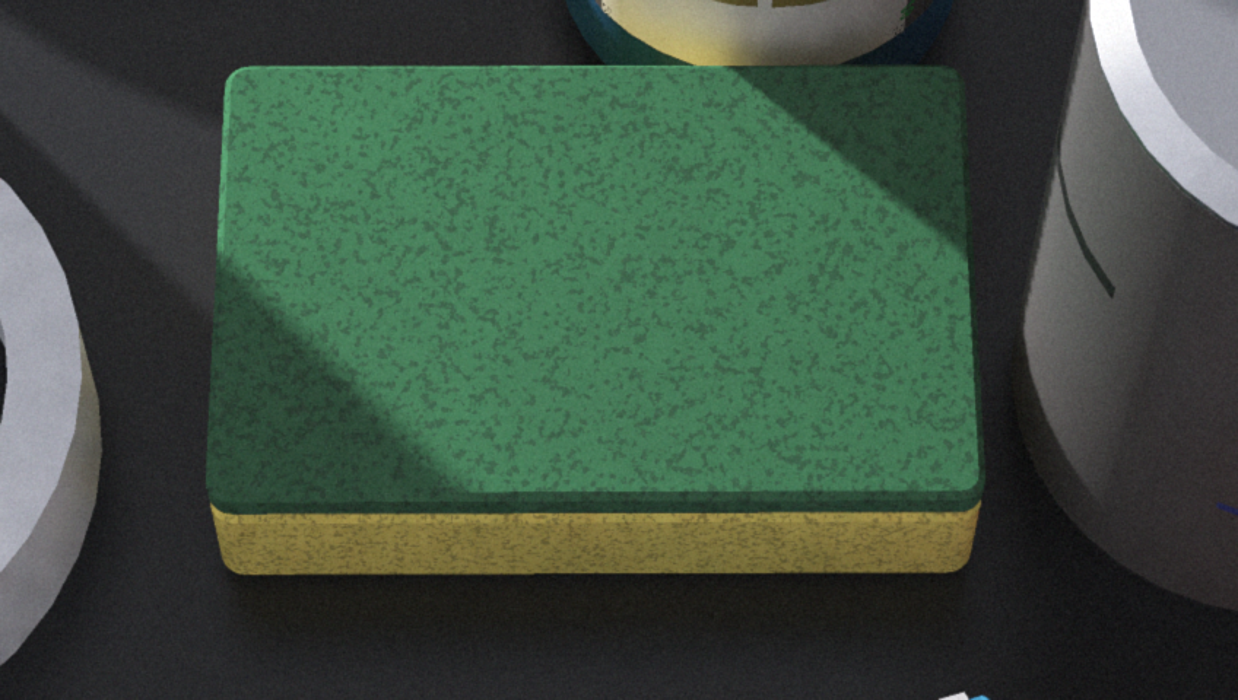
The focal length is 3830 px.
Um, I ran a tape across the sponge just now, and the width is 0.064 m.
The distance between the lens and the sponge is 0.466 m.
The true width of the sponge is 0.064 m.
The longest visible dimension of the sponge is 0.093 m.
